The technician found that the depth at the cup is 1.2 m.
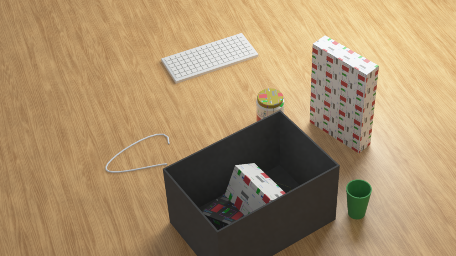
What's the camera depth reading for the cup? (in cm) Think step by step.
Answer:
Distance from the camera = 120.0 cm (given)
Answer: 120.0 cm
